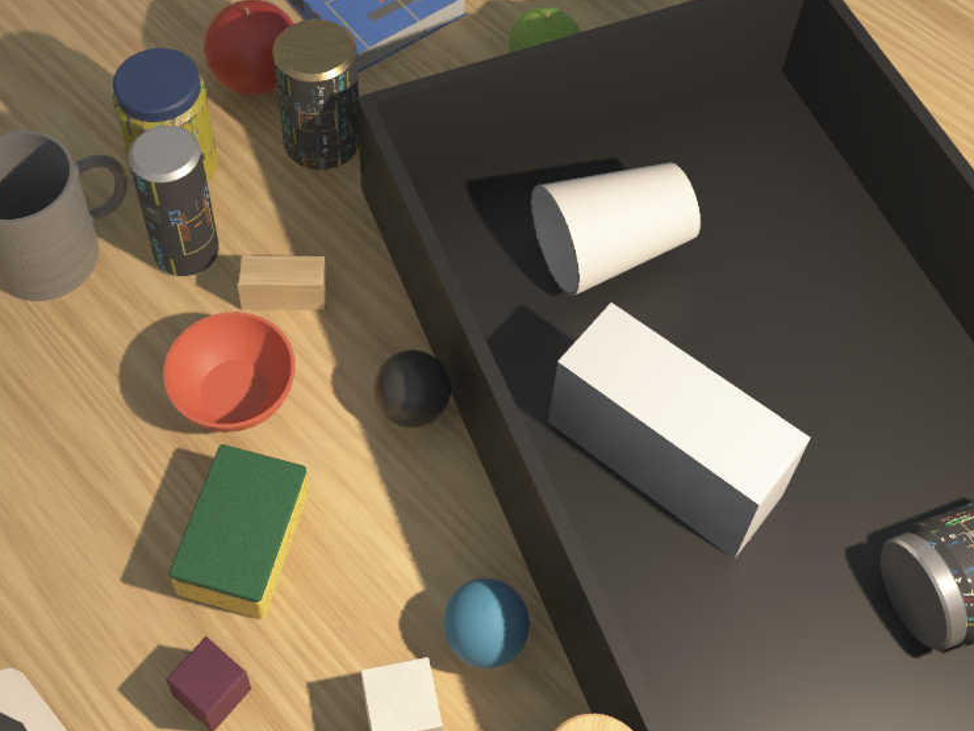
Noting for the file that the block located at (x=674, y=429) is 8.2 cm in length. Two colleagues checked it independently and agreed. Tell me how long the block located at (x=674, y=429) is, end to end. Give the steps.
Actual size = 8.2 cm (from the question)
So the length is 8.2 cm.
